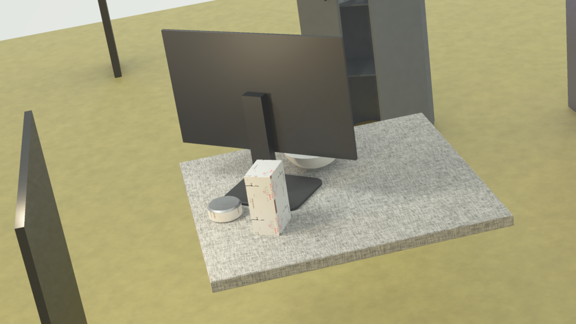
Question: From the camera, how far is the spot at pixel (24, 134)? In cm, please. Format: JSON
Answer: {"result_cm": 265}

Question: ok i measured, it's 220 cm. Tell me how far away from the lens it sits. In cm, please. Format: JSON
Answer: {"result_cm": 220}

